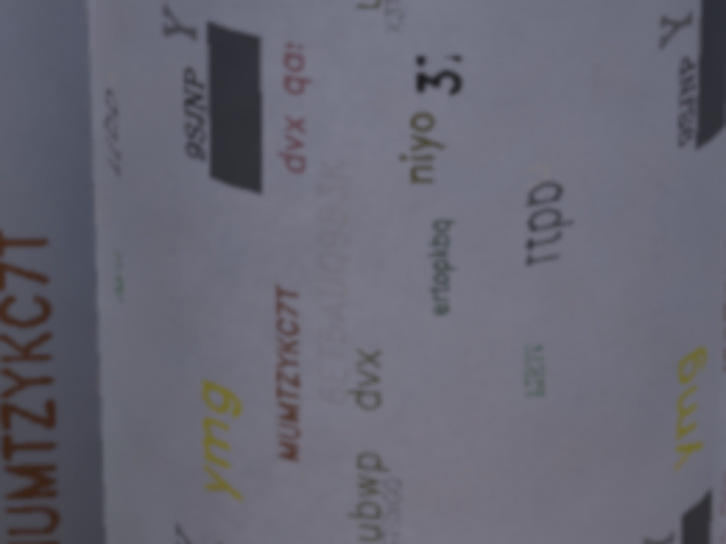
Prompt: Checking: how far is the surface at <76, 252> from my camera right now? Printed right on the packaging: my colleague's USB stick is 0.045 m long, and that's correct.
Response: 0.636 m

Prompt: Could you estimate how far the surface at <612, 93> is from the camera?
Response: 0.55 m

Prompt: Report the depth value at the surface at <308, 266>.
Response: 0.557 m

